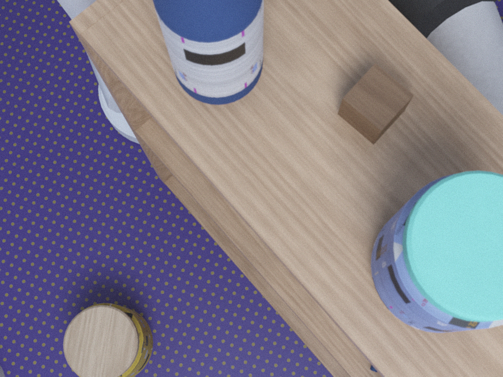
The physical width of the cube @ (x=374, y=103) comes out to 3.3 centimetres.
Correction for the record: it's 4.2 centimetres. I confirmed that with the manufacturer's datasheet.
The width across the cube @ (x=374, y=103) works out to 4.2 centimetres.
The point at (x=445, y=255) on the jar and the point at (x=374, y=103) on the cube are 16.3 centimetres apart.
